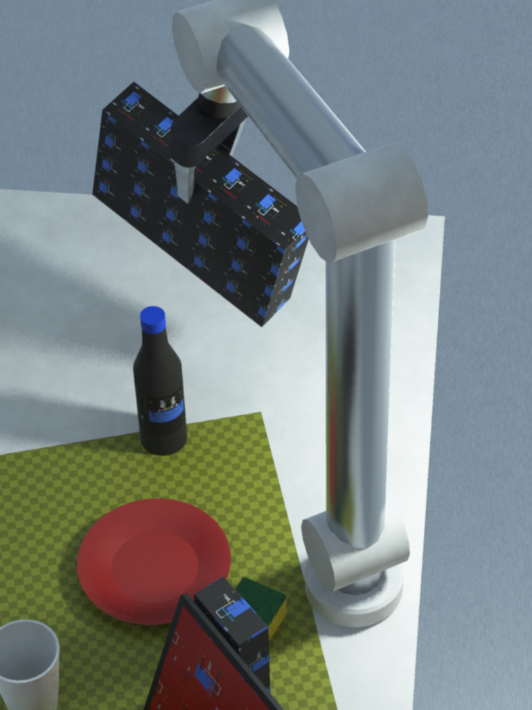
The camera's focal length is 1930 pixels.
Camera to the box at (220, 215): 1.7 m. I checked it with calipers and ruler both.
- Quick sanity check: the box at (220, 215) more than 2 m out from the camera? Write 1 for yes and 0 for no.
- 0
